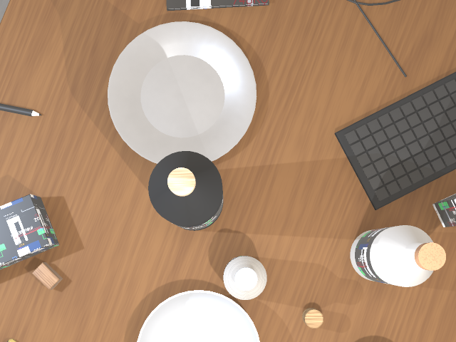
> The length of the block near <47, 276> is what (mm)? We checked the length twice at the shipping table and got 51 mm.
51 mm.
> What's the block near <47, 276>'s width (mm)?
32 mm.
